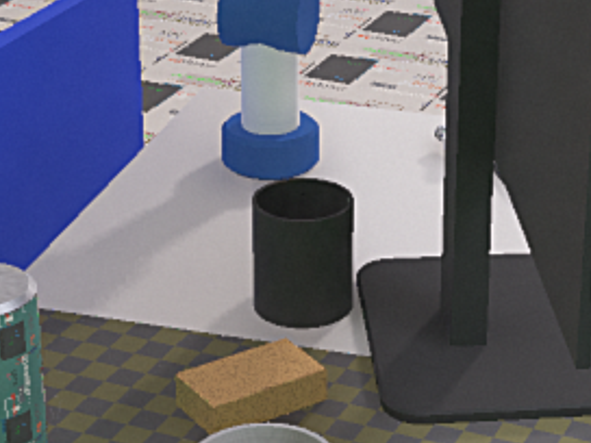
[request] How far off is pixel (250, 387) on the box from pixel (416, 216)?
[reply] Roughly 324 mm.
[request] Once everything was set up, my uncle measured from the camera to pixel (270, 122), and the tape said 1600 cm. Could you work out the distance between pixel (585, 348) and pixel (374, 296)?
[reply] Roughly 379 mm.
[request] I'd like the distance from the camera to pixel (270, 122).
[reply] About 1560 mm, going by the photo. Is 1600 cm a typo?
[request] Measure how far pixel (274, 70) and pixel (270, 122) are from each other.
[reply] Roughly 46 mm.
